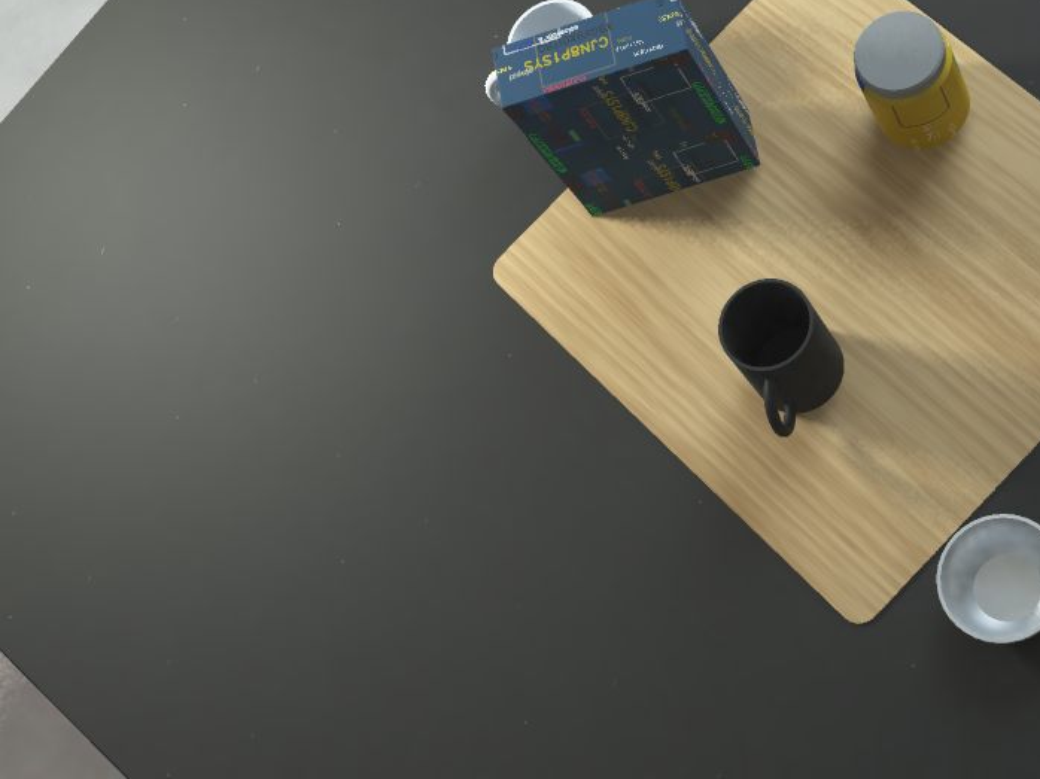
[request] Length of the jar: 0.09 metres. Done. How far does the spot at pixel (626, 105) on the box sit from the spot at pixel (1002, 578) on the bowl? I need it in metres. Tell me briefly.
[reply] 0.35 metres
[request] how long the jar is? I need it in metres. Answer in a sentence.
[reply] That's given as 0.09 metres.
